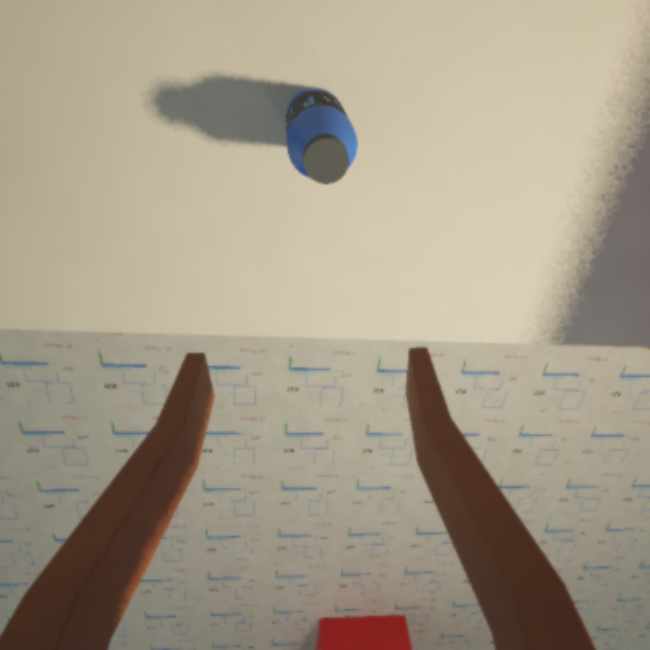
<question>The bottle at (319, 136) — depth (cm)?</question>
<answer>33.2 centimeters</answer>
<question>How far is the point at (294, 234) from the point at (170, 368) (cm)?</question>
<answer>128.1 centimeters</answer>
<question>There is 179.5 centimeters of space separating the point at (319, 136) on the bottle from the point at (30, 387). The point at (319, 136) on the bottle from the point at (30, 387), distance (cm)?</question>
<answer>179.5 centimeters</answer>
